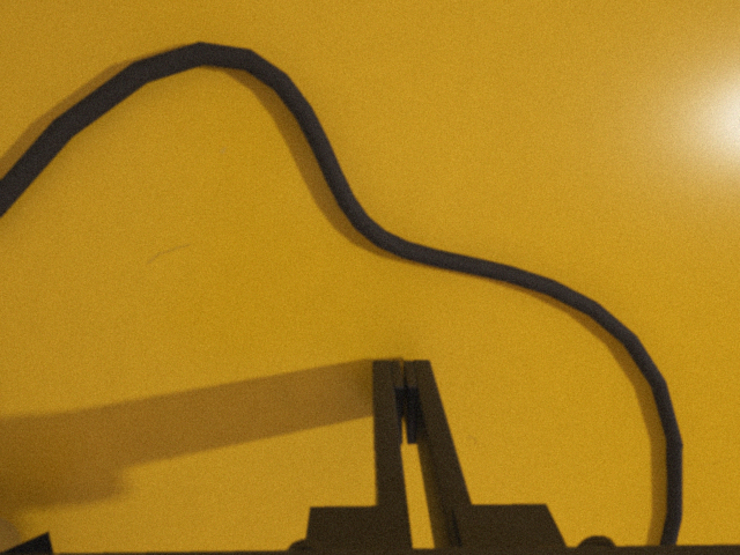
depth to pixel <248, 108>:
11.4 cm
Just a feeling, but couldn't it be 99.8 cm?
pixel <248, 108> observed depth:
11.4 cm
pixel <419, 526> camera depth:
15.6 cm
